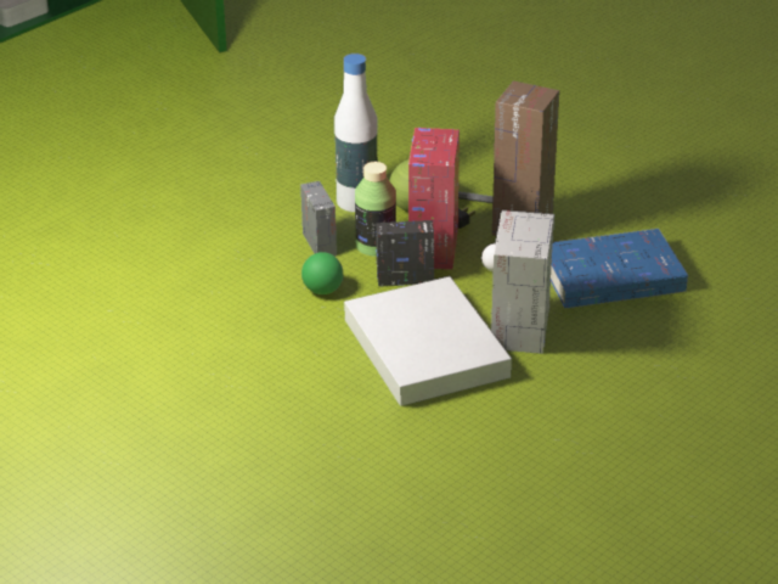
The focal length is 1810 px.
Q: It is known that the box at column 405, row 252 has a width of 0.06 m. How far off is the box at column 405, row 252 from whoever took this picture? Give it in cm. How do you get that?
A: Actual size ~ 6.0 cm (as stated)
Edges: (377, 254), (433, 252)
Size in the image = sqrt((433 - 377)**2 + (254 - 252)**2) = 56 px
Distance = focal length * actual size / size in the image = 1810 * 6.0 / 56 = 193.9 cm
